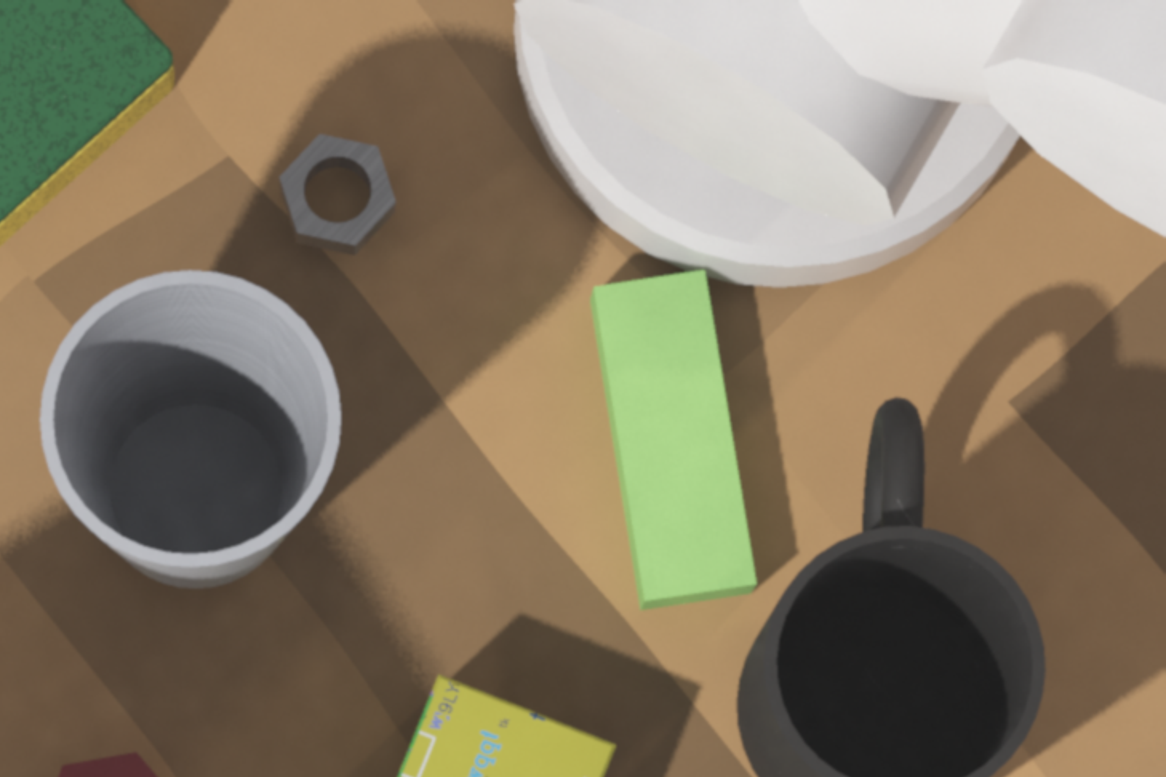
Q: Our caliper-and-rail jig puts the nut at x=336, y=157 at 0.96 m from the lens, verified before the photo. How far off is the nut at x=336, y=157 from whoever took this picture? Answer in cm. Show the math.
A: Distance = 96.0 cm (given)
No estimate is needed, so the answer is 96.0 cm.
